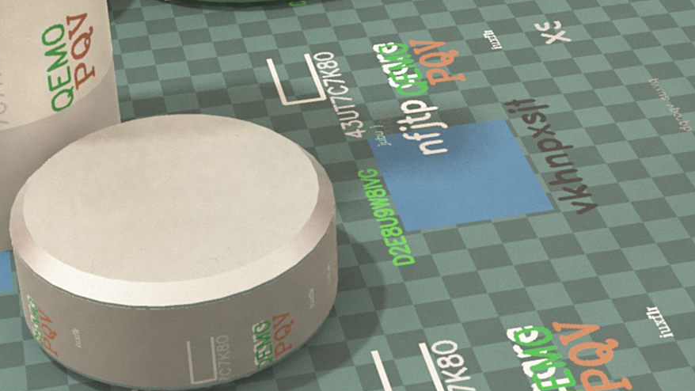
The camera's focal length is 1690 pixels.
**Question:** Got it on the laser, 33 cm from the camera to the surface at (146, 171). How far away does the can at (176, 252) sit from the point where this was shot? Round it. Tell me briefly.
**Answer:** The z-distance from the camera to the can at (176, 252) is 31 cm.

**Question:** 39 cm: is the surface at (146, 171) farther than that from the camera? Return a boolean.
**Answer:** false

